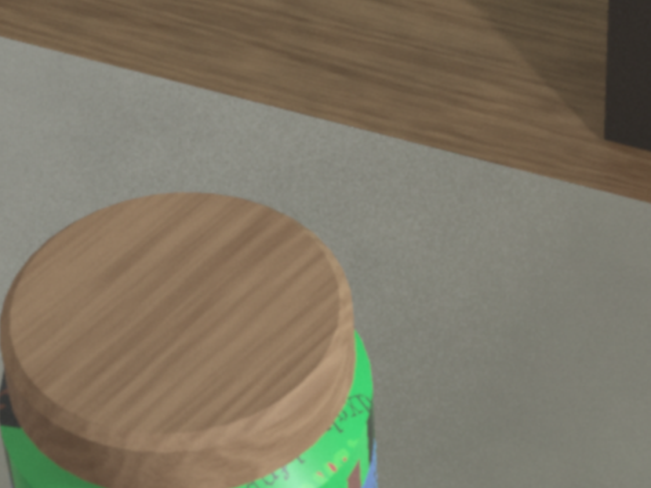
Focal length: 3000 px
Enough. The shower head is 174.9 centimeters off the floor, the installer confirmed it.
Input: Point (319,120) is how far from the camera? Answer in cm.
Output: 72.8 centimeters.
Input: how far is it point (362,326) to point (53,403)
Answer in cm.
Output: 21.7 centimeters.
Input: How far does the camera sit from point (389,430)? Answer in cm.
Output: 65.8 centimeters.
